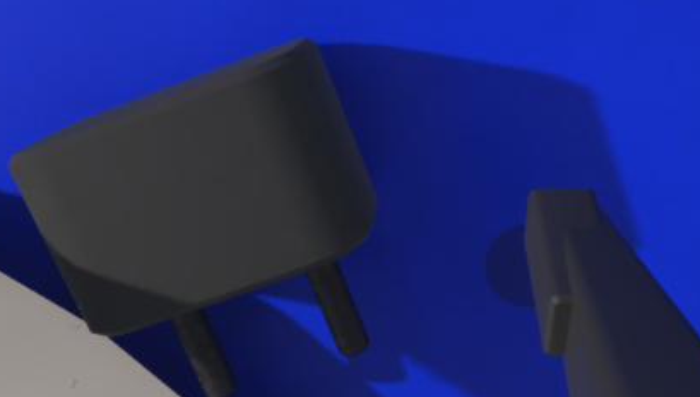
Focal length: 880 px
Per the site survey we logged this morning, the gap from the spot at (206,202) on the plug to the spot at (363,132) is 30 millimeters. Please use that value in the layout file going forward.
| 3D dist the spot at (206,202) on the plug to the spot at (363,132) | 30 millimeters. |
